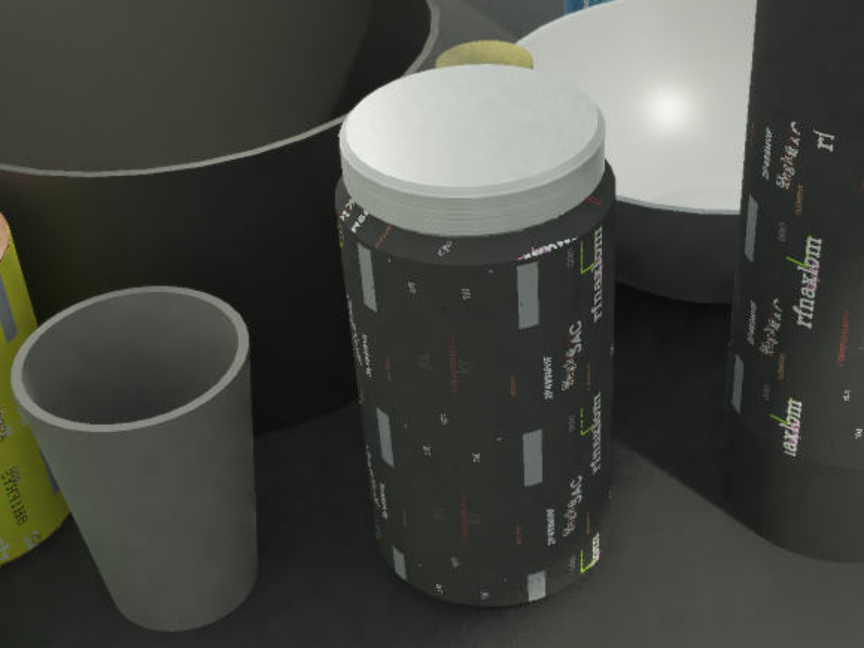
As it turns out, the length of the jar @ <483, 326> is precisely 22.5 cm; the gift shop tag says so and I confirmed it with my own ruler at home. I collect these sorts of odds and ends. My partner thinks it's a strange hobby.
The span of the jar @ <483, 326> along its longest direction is 22.5 cm.
